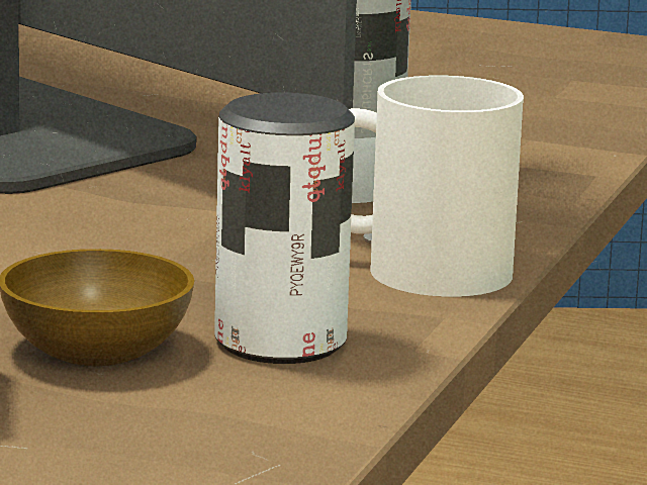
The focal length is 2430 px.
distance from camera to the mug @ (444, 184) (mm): 1273
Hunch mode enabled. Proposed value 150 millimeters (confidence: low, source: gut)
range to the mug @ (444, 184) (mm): 1273
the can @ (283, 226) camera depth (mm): 1163
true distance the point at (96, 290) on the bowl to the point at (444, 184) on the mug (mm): 191
